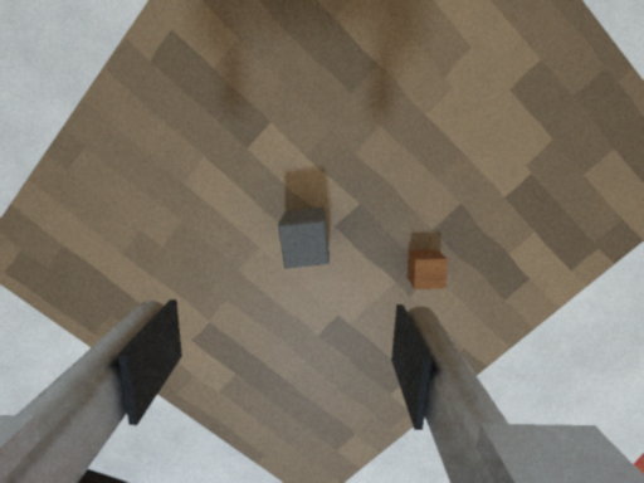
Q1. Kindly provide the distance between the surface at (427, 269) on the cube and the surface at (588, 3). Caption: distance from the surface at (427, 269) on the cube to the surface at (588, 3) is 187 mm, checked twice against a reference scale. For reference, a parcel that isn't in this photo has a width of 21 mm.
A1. 187 mm, as you mentioned.

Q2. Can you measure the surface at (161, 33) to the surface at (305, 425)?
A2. Straight line: 309 mm.

